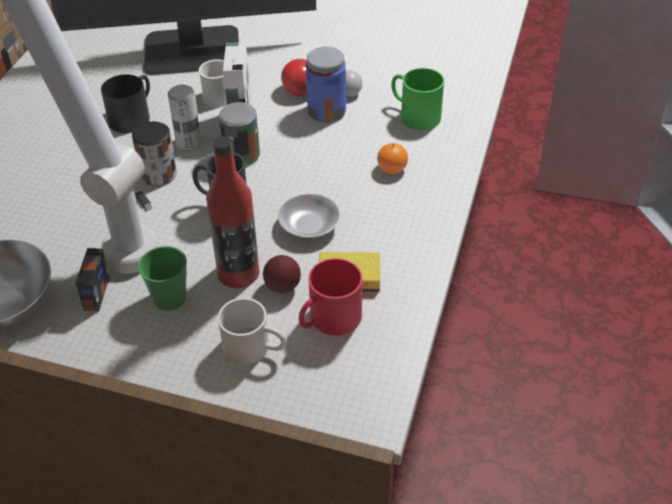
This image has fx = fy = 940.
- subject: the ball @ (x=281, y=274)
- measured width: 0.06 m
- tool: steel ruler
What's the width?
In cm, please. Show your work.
Real size: about 6.0 cm, as given
So the width is 6.0 cm.
